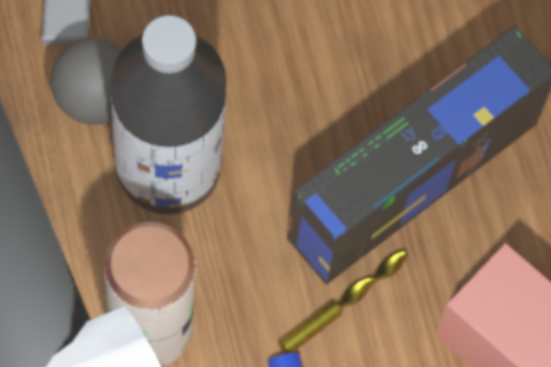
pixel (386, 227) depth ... 5.1 ft
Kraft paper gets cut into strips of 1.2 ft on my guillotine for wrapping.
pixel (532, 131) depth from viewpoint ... 5.3 ft
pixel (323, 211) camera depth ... 4.9 ft
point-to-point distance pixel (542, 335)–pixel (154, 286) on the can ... 0.8 ft
